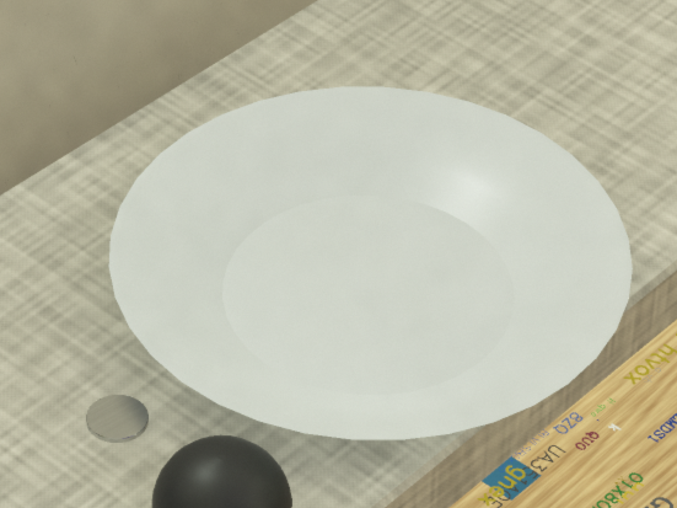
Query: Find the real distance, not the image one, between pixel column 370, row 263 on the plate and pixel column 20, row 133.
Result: I get 5.1 inches.
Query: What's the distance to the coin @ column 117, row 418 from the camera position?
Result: 38.9 inches, roughly.
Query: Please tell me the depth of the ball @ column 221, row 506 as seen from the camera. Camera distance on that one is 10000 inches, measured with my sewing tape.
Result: About 36 inches, going by the photo. Is 10000 inches a typo?
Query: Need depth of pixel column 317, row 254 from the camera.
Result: That's 41.2 inches.
